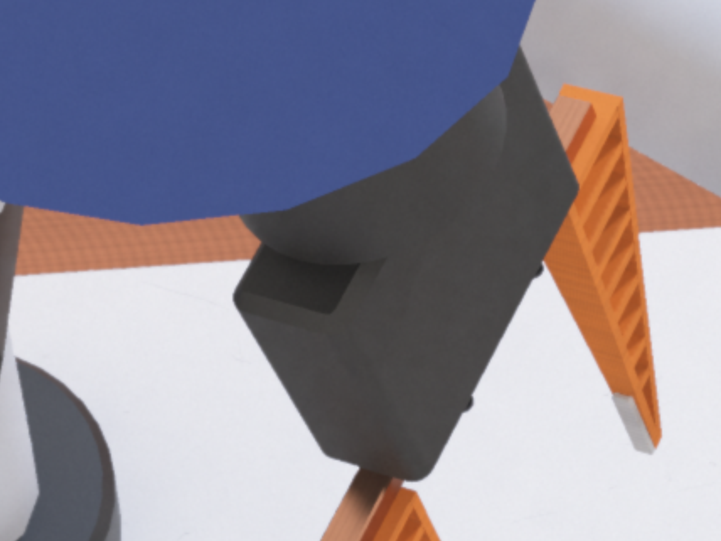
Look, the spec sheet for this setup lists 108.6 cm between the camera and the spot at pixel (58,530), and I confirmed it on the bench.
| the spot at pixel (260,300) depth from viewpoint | 62 cm |
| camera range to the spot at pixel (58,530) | 108.6 cm |
